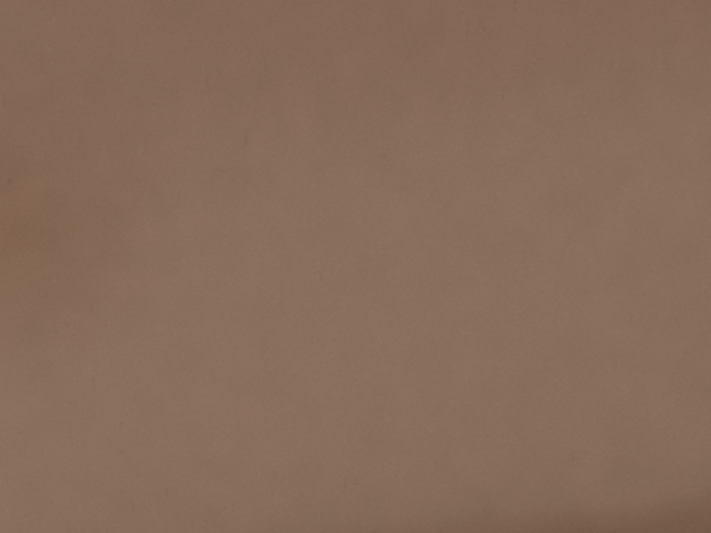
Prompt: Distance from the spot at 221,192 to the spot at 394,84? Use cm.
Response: 4.6 cm.

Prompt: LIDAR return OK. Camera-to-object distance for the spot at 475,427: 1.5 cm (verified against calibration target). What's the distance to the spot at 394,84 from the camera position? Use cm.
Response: 36.2 cm.

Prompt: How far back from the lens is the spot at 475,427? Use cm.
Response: I think there's been a mix-up: it looks like 40.7 cm, not 1.5 cm.

